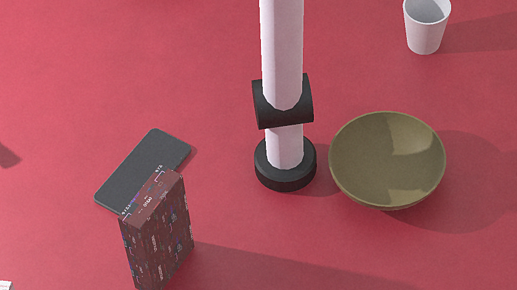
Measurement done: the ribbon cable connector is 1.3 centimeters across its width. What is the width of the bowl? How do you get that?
Distance ~ 184.1 cm
Edge pixels: (328, 160), (445, 160)
Size in the image = 445 - 328 = 117 px
Focal length ~ 1260 px
Real size = distance * size in the image / focal length = 184.1 * 117 / 1260 = 17.1 cm
